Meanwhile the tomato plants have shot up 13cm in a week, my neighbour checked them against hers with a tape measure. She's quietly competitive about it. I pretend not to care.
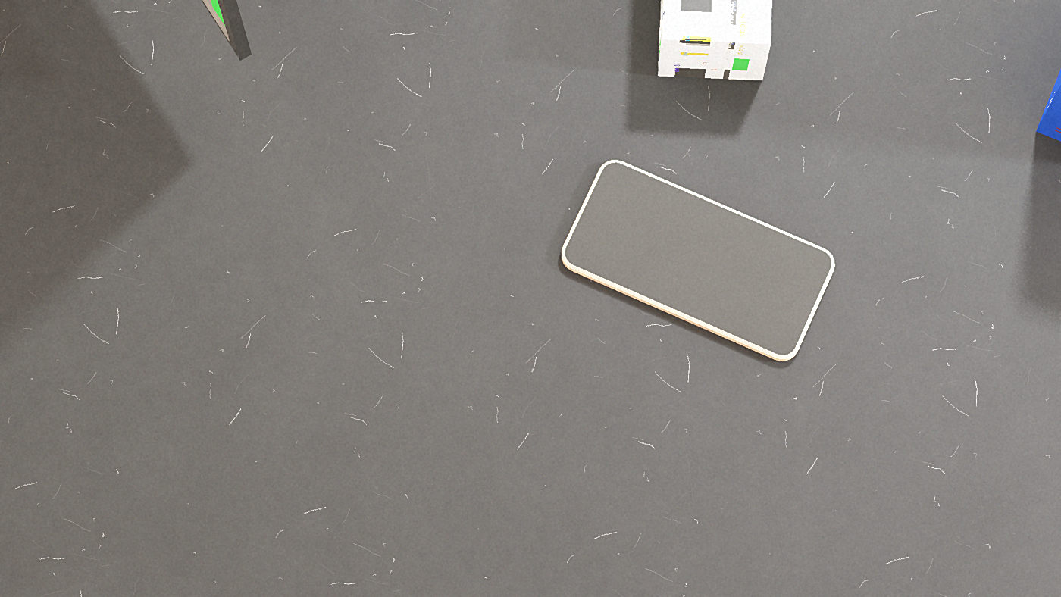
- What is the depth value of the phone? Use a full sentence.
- The phone has a depth from the camera of 175cm.
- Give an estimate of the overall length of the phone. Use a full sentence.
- Along its longest axis, the phone measures 16cm.
